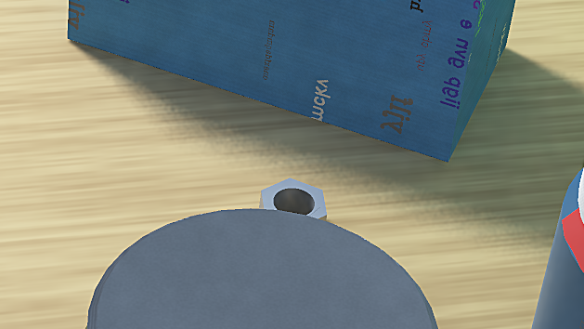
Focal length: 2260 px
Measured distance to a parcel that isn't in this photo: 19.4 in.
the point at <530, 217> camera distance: 28.2 in
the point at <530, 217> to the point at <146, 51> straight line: 5.5 in
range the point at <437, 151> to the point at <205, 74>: 3.2 in
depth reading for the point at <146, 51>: 29.4 in
